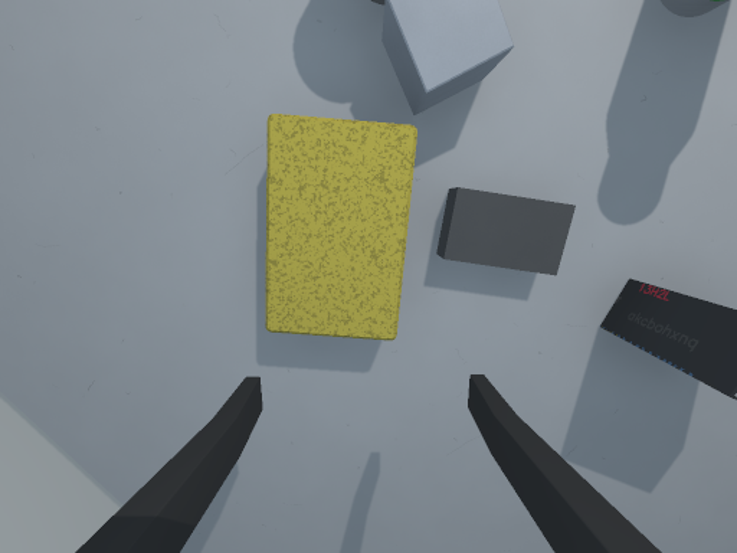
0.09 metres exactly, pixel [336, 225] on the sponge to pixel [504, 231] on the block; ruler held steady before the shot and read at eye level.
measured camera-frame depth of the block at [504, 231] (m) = 0.18
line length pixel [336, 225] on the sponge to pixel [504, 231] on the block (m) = 0.09
